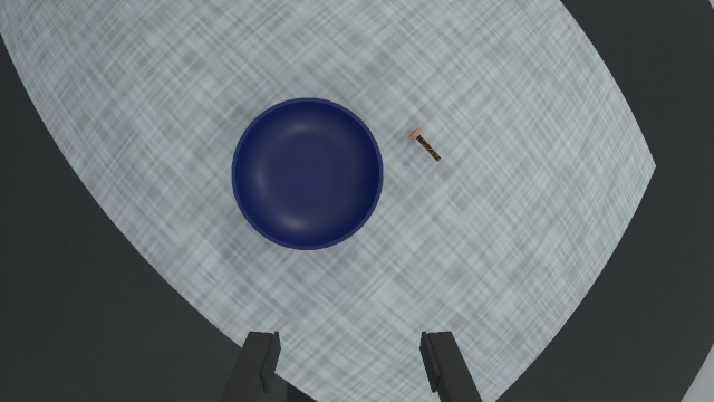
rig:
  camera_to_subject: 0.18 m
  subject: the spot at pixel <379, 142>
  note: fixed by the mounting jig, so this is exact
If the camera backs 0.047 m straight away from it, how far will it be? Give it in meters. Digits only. 0.227
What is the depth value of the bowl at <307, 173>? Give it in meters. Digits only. 0.172
